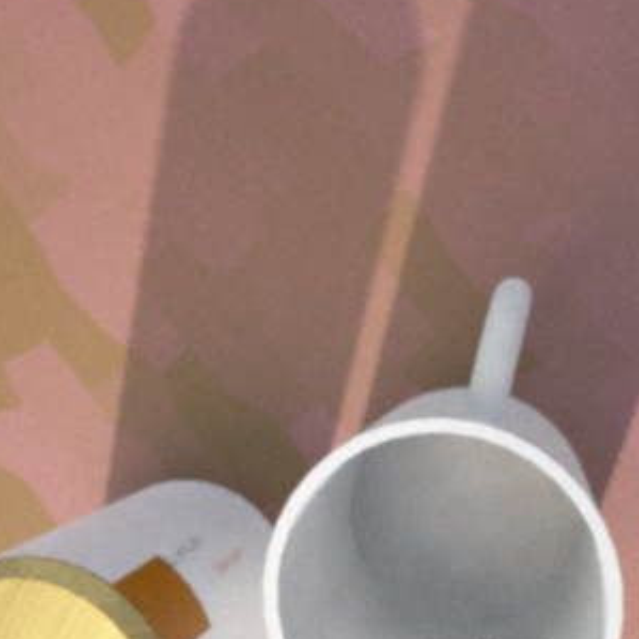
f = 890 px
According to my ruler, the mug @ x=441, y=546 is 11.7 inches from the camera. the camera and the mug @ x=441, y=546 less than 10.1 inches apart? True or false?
false
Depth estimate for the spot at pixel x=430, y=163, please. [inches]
11.9 inches
